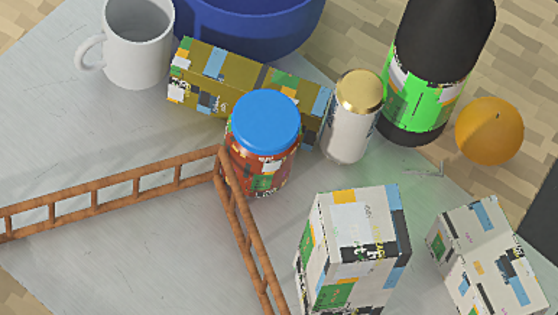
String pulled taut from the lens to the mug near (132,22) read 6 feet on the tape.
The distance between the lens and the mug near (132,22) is 6 feet.
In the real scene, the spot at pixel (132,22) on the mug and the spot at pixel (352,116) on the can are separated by 1 foot, point to point.
